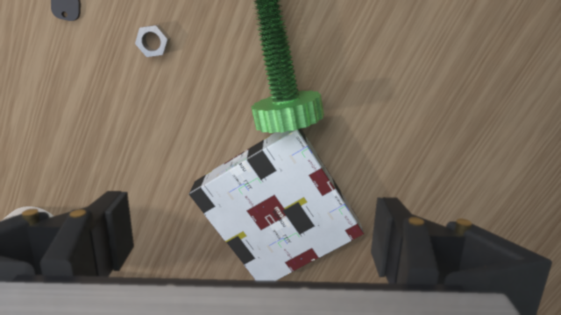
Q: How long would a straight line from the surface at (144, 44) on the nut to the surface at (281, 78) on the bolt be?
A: 3.9in
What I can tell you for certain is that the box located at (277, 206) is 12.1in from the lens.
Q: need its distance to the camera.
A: 12.1in
